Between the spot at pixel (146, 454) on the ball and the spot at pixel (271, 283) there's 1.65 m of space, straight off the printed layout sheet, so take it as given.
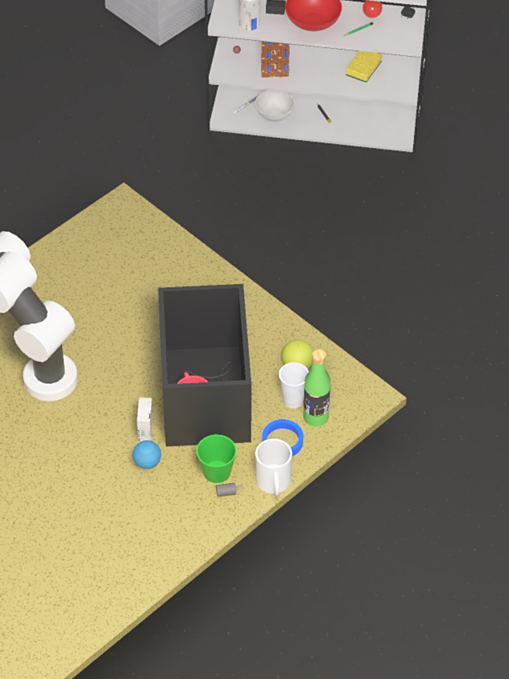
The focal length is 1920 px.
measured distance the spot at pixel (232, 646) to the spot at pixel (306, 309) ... 1.33 m
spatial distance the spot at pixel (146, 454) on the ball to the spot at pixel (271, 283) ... 1.65 m
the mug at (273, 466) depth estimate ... 5.11 m
